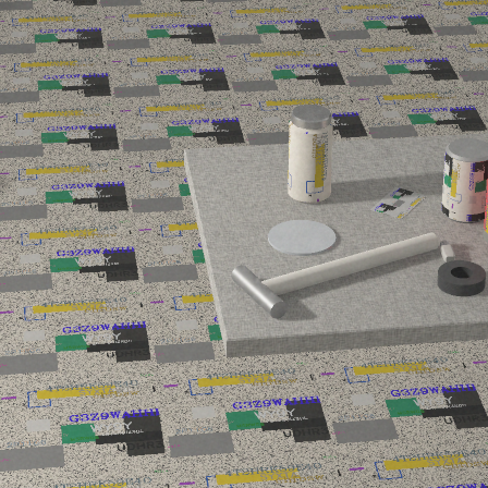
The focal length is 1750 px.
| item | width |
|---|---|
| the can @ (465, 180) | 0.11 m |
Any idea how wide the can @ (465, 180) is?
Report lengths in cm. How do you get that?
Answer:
Actual span = 11.0 cm (as stated)
There's nothing to calculate: the width is 11.0 cm.
